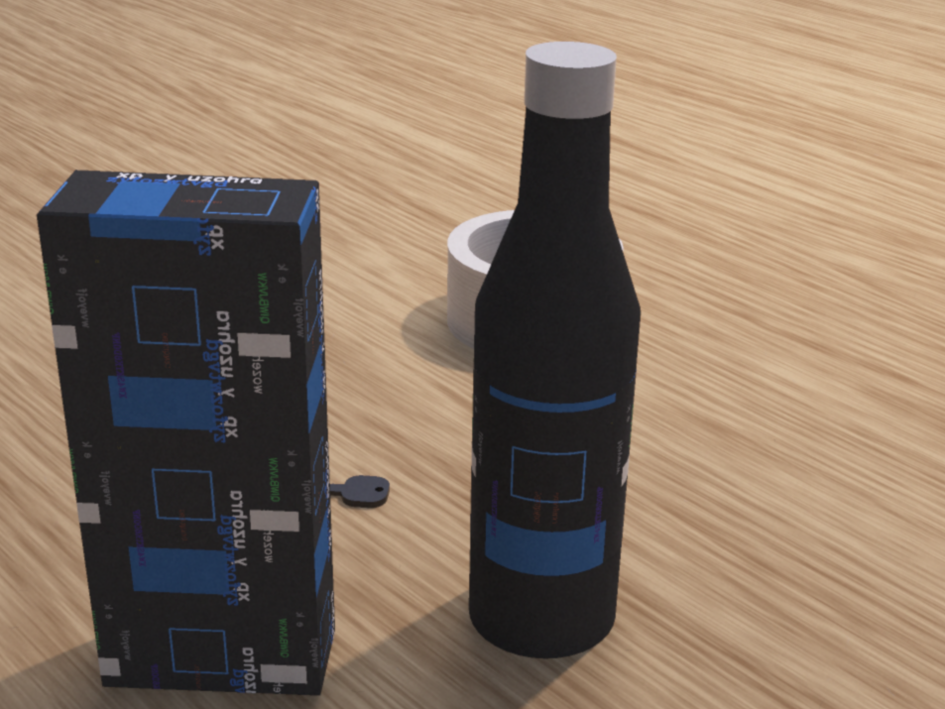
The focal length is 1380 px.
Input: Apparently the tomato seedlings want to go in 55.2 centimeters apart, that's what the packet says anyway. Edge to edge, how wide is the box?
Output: about 8.6 centimeters
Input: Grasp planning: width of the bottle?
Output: about 5.8 centimeters
